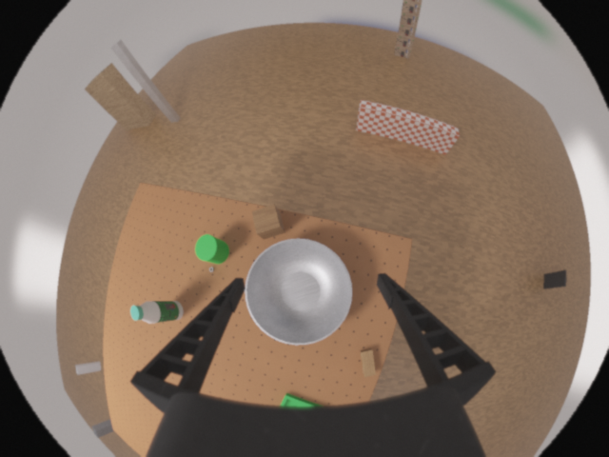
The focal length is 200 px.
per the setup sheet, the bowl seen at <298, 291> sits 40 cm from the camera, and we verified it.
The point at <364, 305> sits 38.1 cm from the camera.
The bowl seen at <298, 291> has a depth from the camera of 40 cm.
